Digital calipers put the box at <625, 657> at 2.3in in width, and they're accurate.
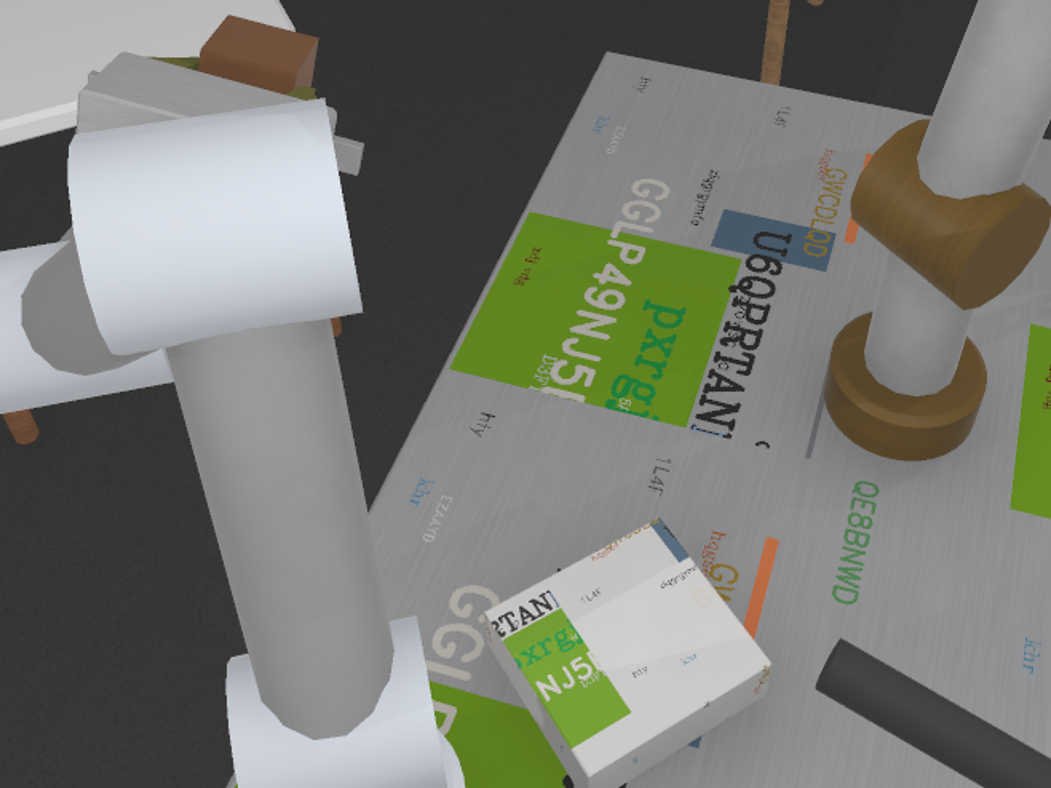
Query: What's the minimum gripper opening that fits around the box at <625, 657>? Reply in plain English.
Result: The span of the box at <625, 657> from edge to edge is 2.3in.
